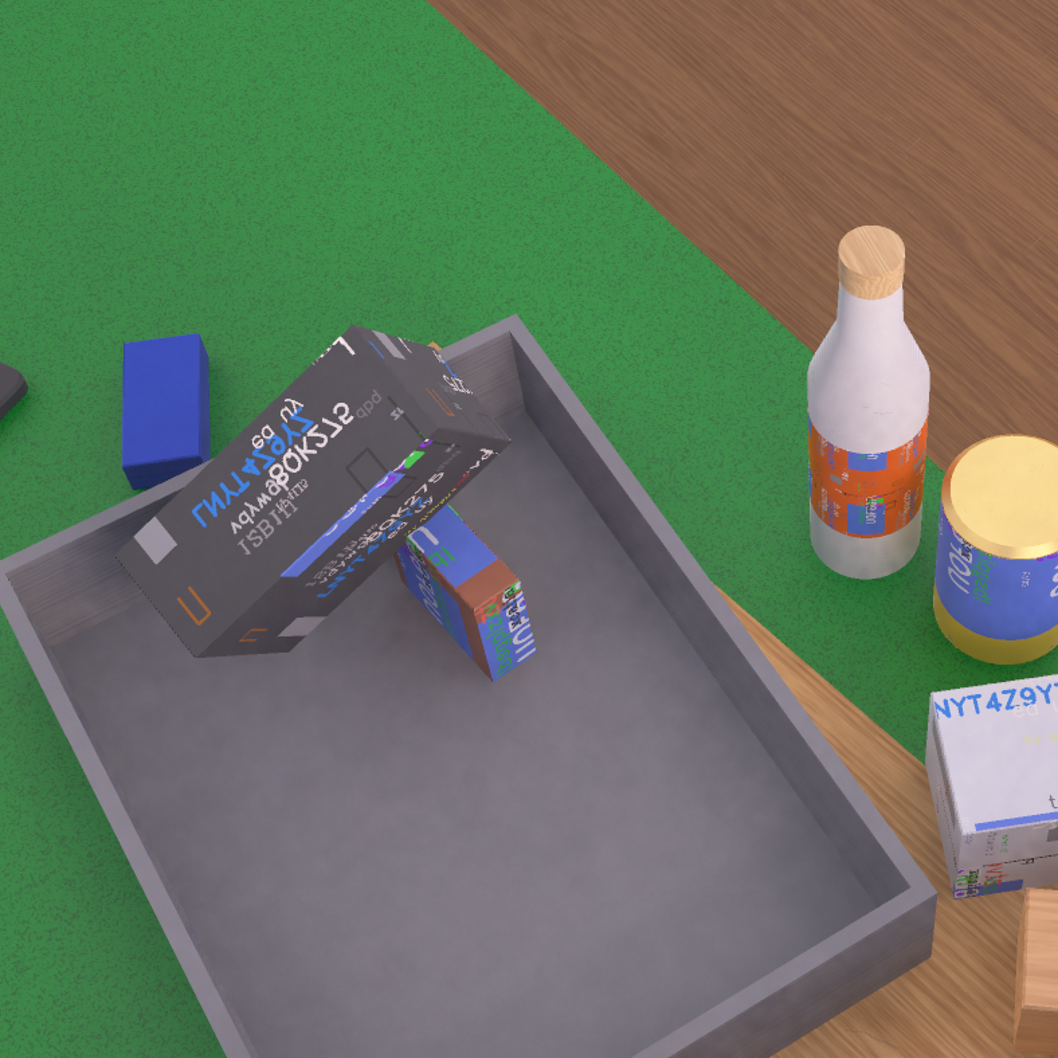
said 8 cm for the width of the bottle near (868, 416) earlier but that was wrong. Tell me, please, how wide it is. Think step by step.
Depth: about 101.8 cm
Opposite edges: (808, 402), (928, 402)
Apparent span = 928 - 808 = 120 px
Focal length: about 2100 px
Physical span = depth * apparent span / focal length = 101.8 * 120 / 2100 = 5.8 cm
